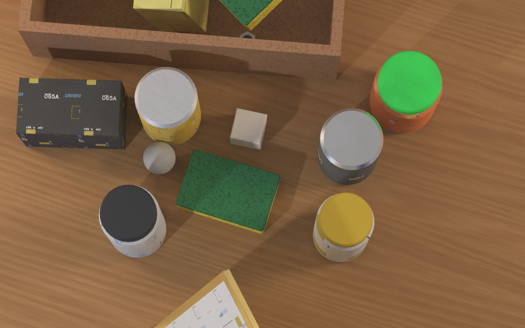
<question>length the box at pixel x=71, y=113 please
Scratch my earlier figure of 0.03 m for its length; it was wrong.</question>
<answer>It measures roughly 0.13 m.</answer>
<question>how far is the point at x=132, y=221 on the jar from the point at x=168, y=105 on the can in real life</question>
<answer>Just about 0.15 m.</answer>
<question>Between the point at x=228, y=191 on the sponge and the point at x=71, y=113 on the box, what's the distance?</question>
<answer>About 0.21 m.</answer>
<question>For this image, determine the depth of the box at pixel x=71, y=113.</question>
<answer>The camera is 1.81 m from the box at pixel x=71, y=113.</answer>
